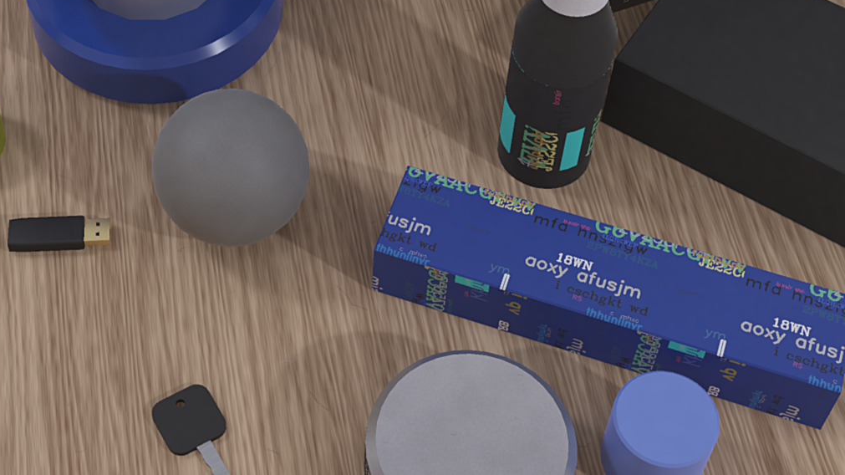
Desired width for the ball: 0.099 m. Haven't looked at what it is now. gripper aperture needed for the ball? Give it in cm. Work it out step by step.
Distance ≈ 71.6 cm
Edge pixels: (151, 167), (308, 167)
Size in the image = 308 - 151 = 157 px
Focal length ≈ 1640 px
Physical size = distance × size in the image / focal length = 71.6 × 157 / 1640 = 6.9 cm
